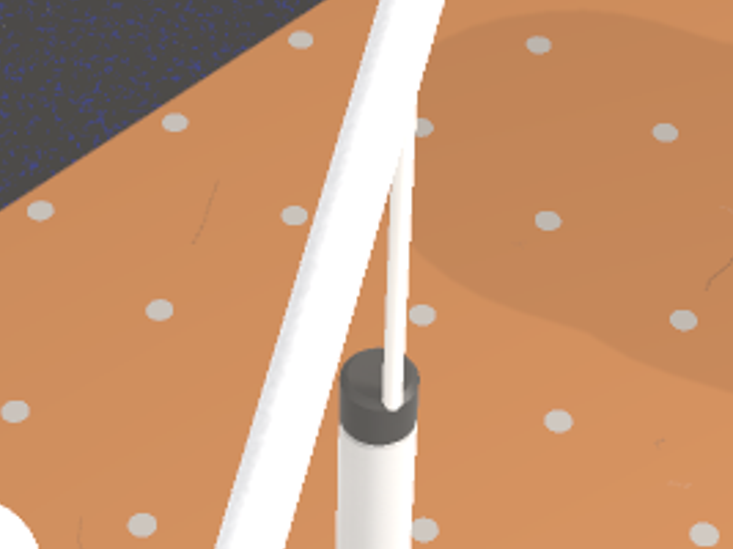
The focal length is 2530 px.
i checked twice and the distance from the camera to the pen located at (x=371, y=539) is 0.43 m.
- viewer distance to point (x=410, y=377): 0.41 m
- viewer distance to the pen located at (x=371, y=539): 0.43 m
